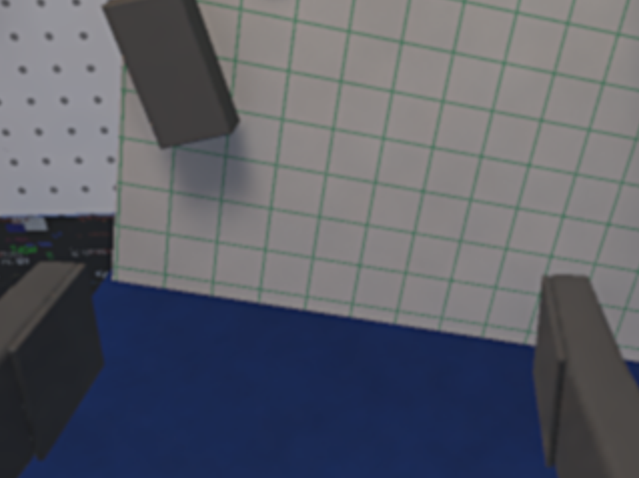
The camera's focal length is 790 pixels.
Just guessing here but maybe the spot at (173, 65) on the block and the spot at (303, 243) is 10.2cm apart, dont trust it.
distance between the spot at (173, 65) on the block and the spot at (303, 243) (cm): 9.1
